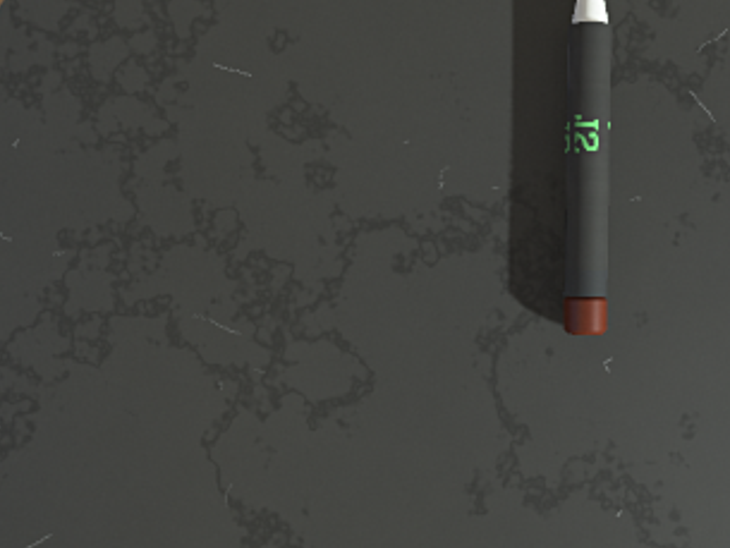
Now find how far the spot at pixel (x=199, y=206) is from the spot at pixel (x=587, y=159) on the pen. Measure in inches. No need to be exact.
Around 4 inches, point to point.
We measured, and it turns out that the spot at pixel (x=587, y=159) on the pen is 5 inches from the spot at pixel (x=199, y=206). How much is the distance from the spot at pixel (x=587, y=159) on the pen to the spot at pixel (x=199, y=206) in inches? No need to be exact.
I'll go with the given 5 inches.
